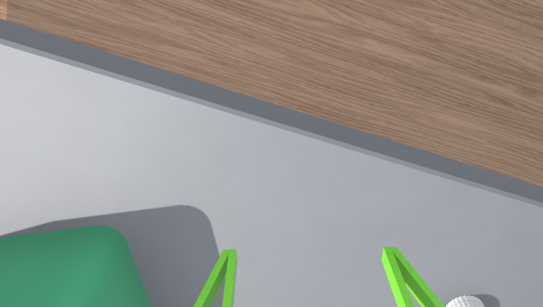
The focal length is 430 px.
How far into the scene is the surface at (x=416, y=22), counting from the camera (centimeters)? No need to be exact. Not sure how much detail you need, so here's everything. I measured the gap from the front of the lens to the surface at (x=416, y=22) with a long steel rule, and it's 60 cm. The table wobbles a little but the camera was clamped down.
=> 60 cm
